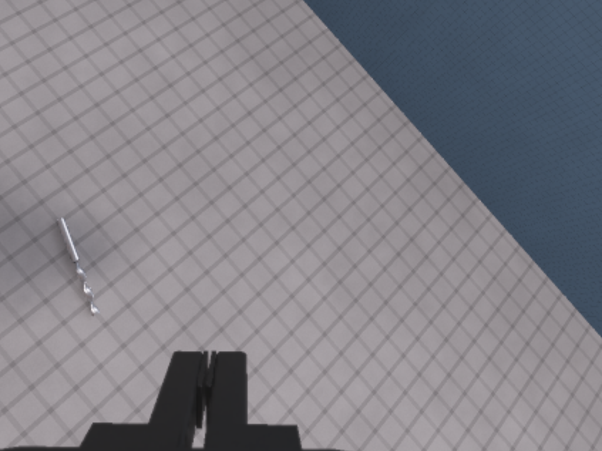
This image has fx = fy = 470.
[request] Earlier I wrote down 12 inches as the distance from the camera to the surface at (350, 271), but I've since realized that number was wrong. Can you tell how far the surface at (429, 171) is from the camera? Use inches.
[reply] 13.6 inches.
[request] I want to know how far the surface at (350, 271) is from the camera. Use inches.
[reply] It's roughly 12.1 inches from the lens.
